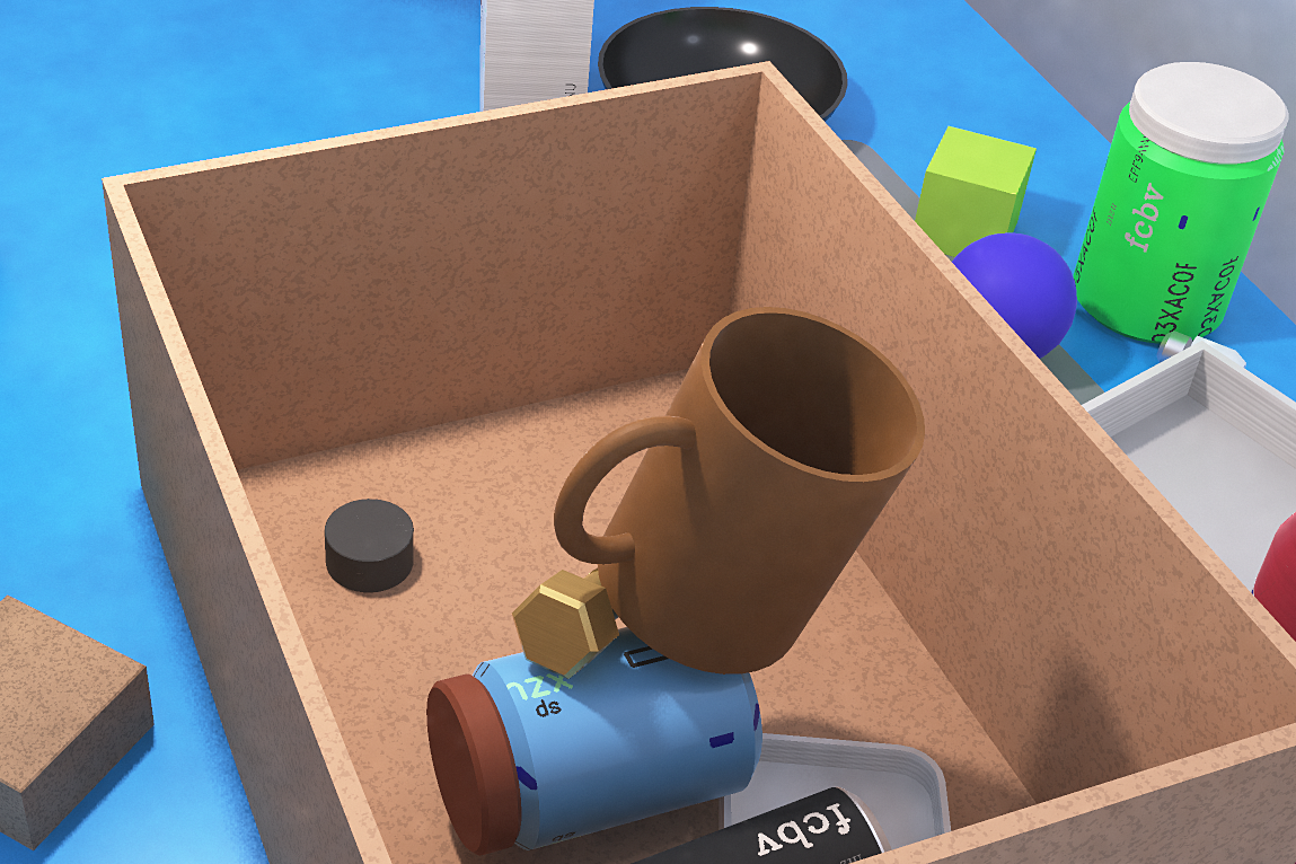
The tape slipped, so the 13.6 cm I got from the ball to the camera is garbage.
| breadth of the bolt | 3.8 cm |
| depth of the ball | 91.5 cm |
